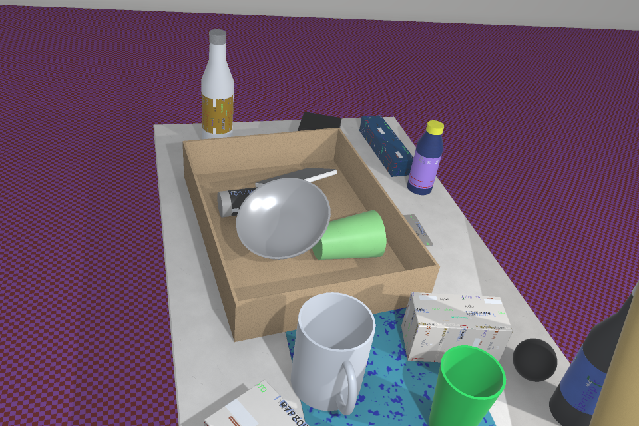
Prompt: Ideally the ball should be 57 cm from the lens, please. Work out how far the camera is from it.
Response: 75.8 cm

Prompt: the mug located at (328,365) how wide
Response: 8.6 cm

